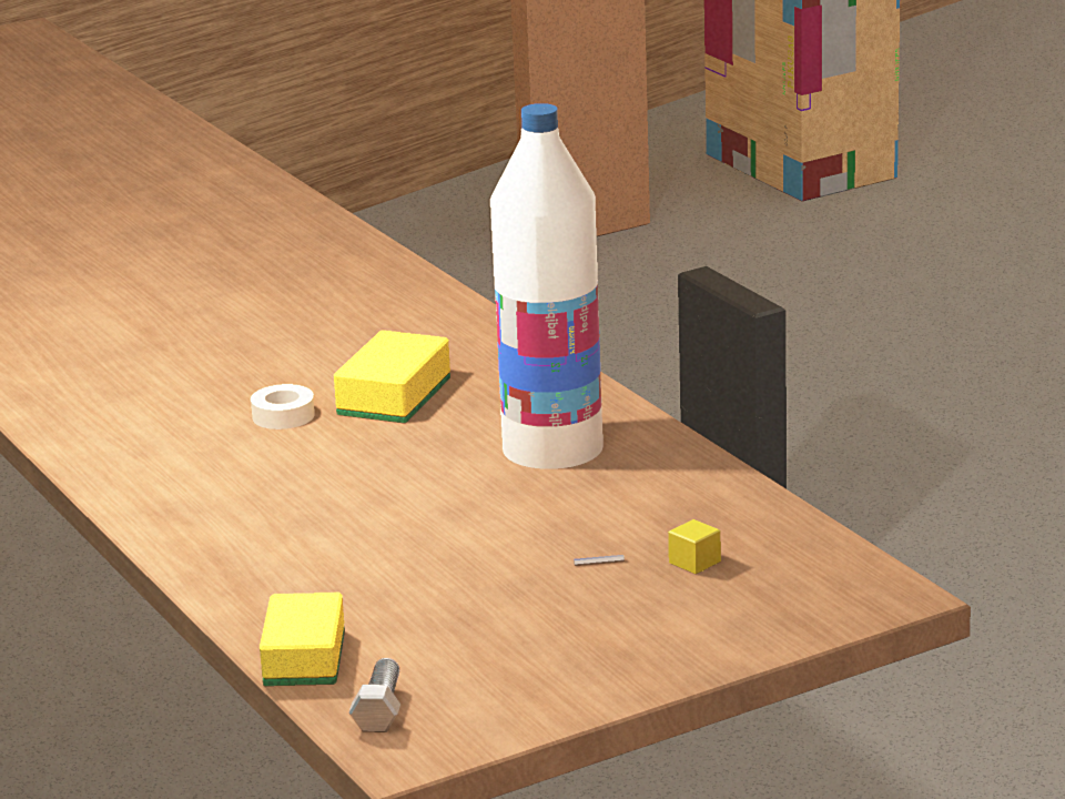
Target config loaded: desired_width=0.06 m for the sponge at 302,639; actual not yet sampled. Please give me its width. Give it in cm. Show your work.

Depth ≈ 214.0 cm
Opposite edges: (262, 639), (343, 639)
Size in the image = 343 - 262 = 81 px
Focal length ≈ 2850 px
Physical size = depth × size in the image / focal length = 214.0 × 81 / 2850 = 6.1 cm
